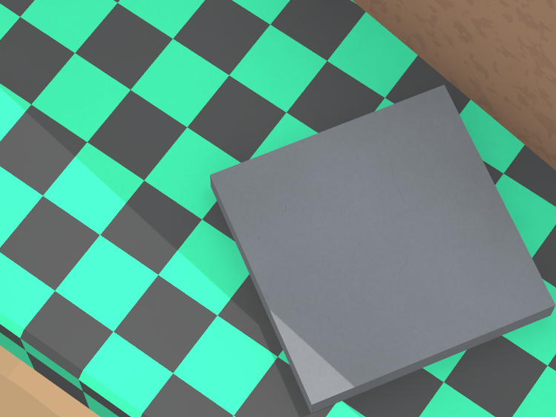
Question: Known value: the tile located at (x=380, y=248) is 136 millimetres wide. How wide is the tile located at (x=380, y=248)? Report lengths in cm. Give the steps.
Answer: True size = 13.6 cm, as given
Answer: 13.6 cm
